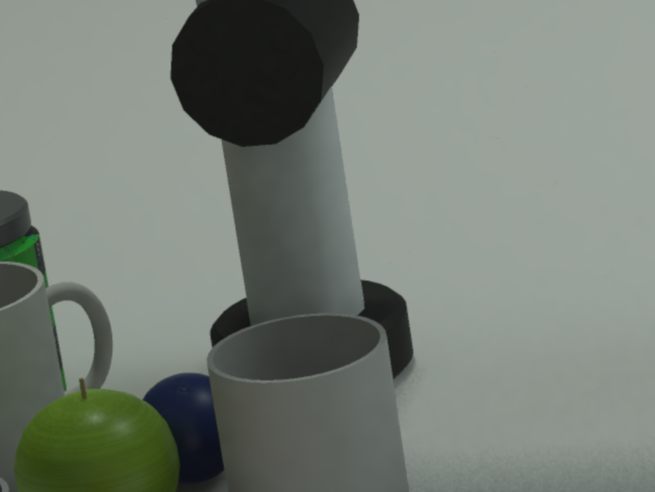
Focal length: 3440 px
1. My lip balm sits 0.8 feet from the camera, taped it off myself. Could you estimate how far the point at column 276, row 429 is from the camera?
5.4 feet
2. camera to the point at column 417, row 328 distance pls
6.4 feet
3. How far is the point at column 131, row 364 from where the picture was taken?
6.4 feet
